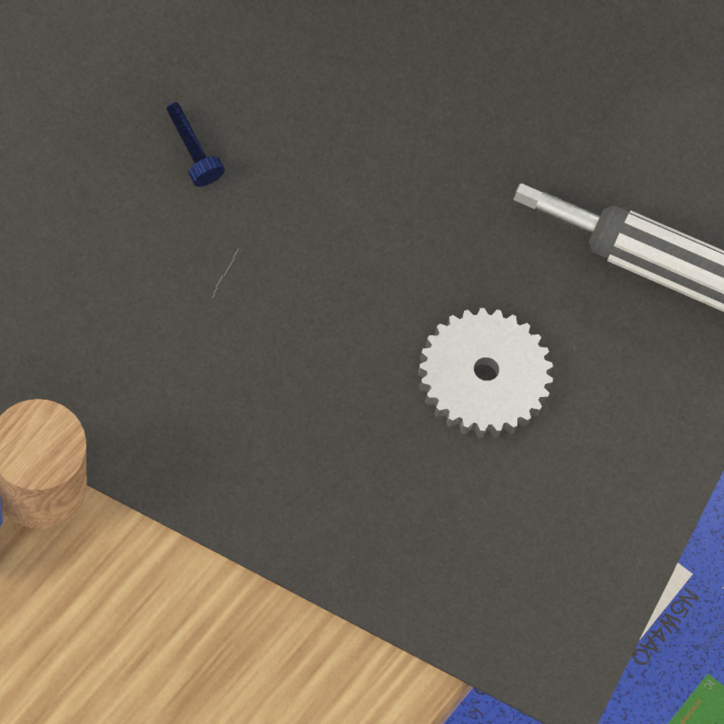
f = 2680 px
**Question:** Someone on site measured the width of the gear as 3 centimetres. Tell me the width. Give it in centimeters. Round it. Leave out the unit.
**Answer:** 3

